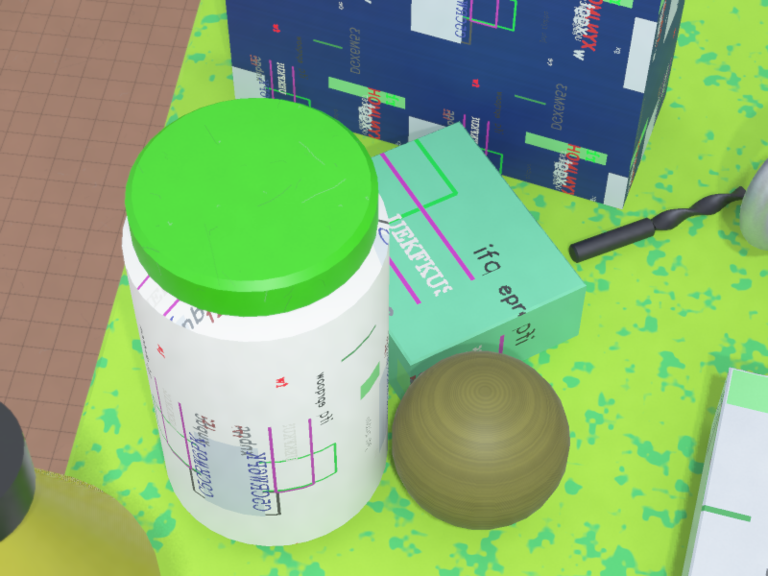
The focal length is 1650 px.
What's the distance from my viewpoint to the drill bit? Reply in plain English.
The drill bit sits about 60.4 centimeters away.
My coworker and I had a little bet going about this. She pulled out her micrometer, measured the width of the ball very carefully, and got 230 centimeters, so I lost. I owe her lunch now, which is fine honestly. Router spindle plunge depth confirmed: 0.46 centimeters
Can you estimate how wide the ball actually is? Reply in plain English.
About 5.5 centimeters, going by the photo. Is 230 centimeters a typo?
